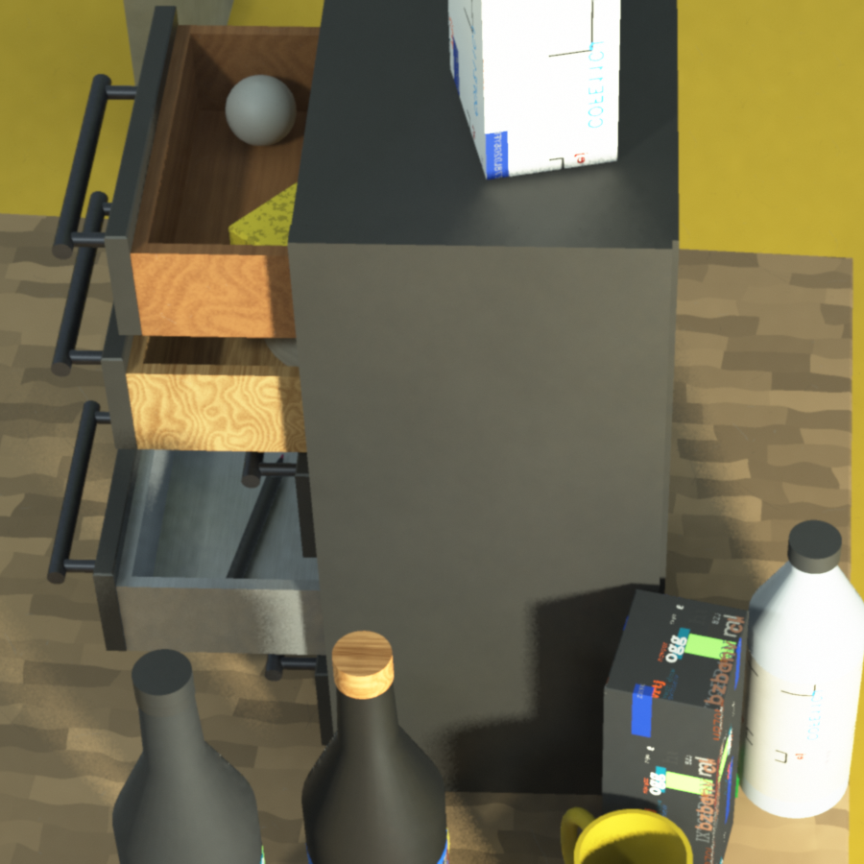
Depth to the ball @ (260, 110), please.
~1.51 meters.

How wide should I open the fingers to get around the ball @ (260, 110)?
~0.04 meters.

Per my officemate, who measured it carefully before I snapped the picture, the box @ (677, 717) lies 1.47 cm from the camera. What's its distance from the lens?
I think there's been a mix-up: it looks like 1.47 meters, not 1.47 cm.

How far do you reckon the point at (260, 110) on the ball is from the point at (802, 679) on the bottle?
~0.45 meters.

